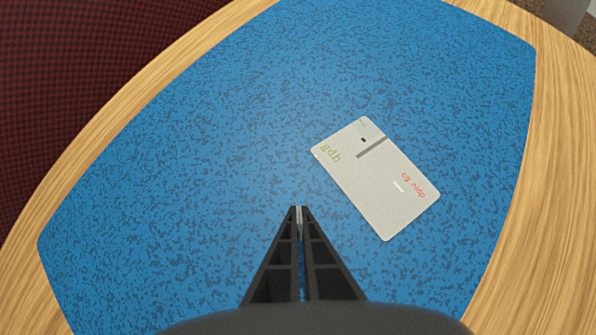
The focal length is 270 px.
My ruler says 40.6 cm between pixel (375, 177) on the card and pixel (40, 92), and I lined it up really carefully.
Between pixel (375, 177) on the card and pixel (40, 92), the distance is 40.6 cm.
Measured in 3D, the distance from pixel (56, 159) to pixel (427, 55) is 48.5 cm.
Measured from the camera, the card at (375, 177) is 13.8 cm away.
